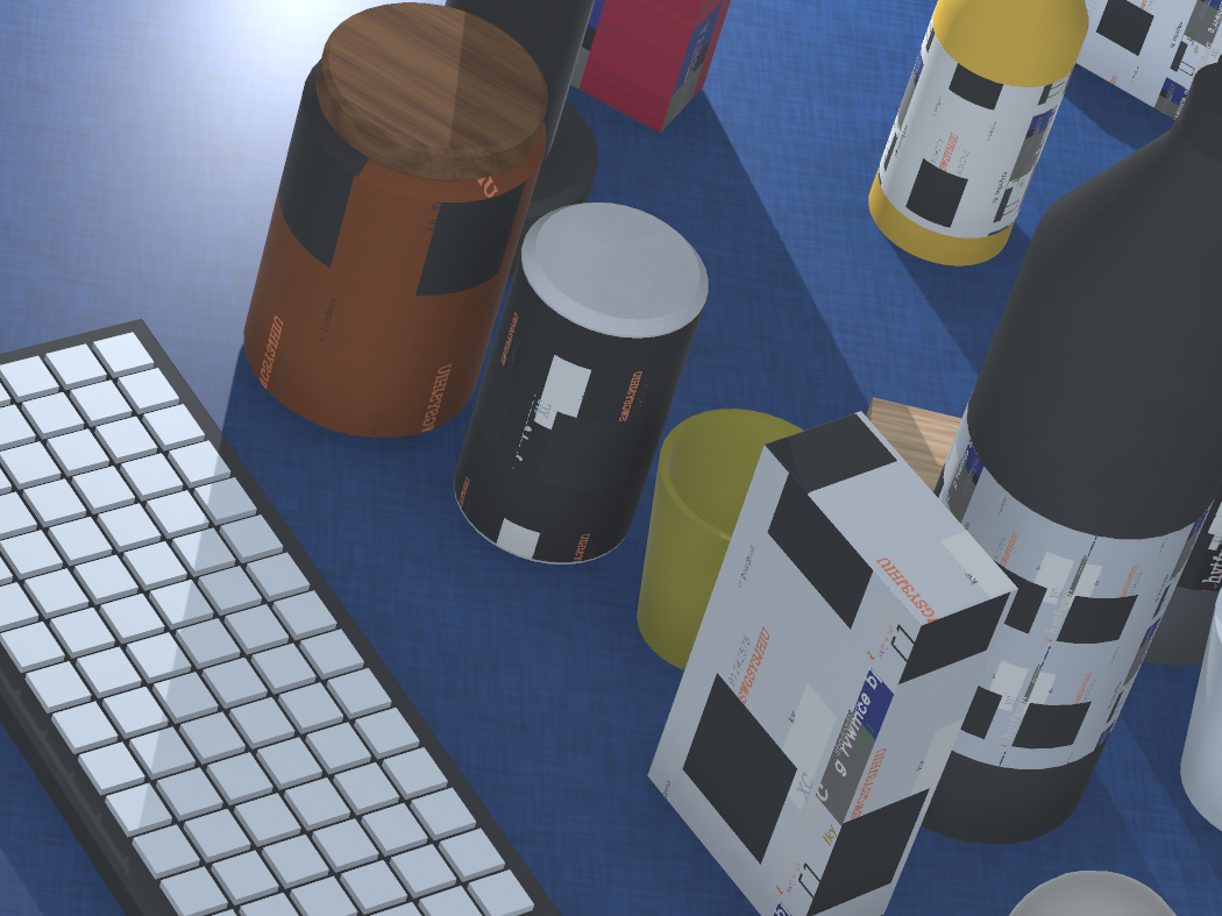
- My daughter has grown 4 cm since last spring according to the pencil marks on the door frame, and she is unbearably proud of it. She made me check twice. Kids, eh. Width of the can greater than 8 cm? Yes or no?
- No
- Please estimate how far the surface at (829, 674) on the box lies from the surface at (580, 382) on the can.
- 16 cm
